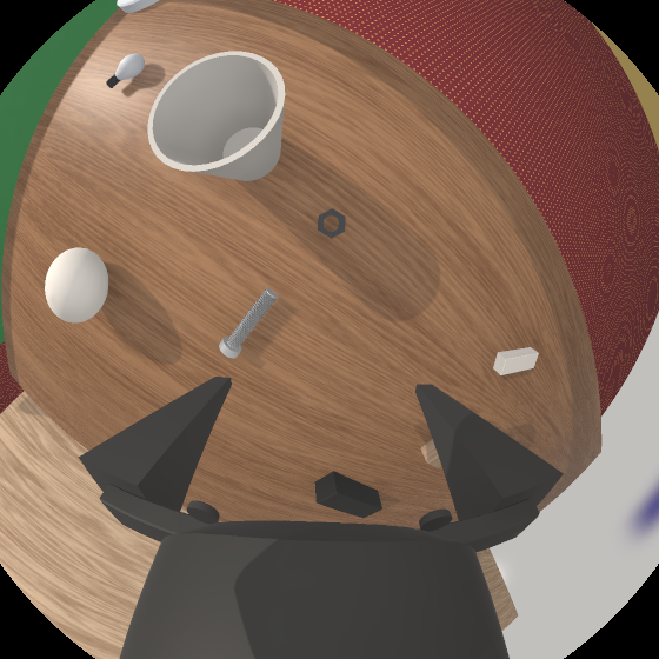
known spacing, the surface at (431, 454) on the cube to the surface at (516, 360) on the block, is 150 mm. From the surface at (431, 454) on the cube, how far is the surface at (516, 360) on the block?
150 mm
